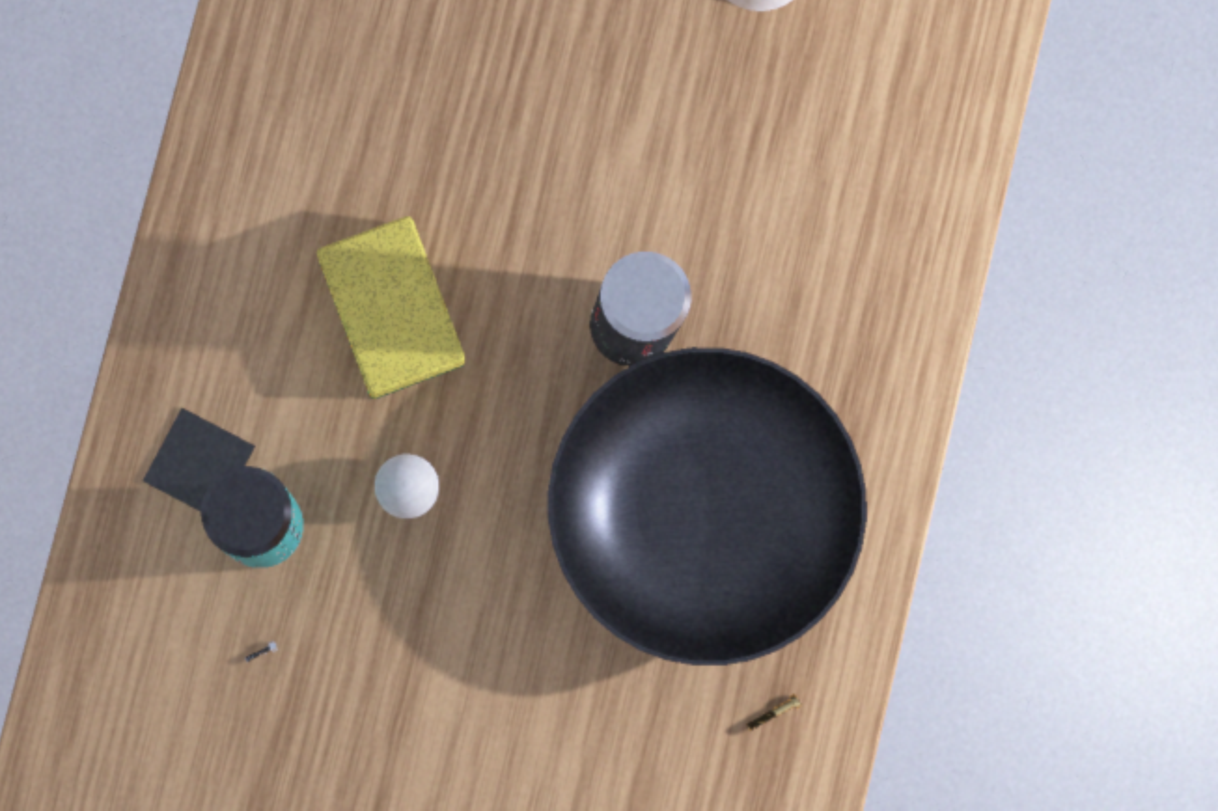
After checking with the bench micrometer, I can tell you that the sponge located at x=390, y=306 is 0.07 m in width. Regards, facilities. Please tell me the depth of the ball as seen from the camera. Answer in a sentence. The camera is 1.93 m from the ball.
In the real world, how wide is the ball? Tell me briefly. 0.04 m wide.
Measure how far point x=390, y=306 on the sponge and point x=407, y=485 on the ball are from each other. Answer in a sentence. I get 0.13 m.
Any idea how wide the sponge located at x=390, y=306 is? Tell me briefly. 0.07 m wide.
